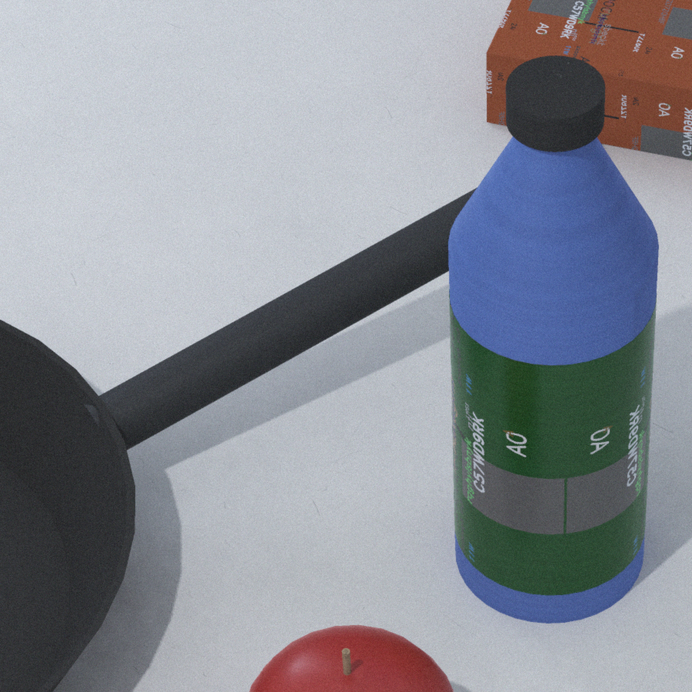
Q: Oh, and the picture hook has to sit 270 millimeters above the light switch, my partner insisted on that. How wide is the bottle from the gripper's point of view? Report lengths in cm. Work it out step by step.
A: Distance: about 90.0 cm
Endpoints: (450, 339), (653, 339)
Size in the image = 653 - 450 = 203 px
Focal length: about 2800 px
Actual size = distance * size in the image / focal length = 90.0 * 203 / 2800 = 6.5 cm
